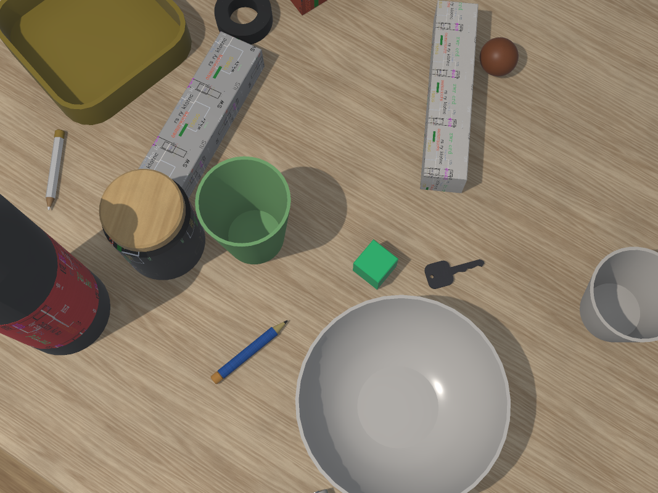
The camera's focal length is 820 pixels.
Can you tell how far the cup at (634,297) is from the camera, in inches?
31.1 inches.
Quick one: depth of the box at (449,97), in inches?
32 inches.
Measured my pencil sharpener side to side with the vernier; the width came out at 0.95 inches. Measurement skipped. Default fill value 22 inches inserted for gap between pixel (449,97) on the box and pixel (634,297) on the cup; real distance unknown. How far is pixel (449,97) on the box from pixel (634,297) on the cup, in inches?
10.5 inches.
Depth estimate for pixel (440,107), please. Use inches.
31.8 inches.
